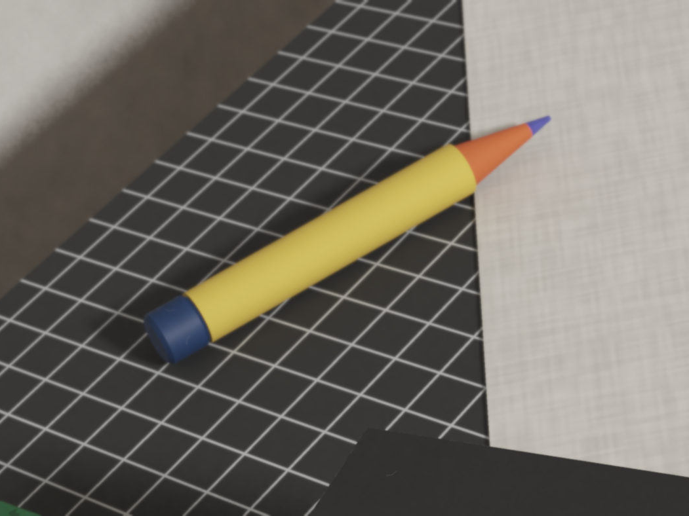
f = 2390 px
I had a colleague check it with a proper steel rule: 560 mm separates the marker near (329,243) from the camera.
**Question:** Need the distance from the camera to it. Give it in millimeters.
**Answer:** 560 mm

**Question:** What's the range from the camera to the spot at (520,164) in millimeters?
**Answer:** 584 mm

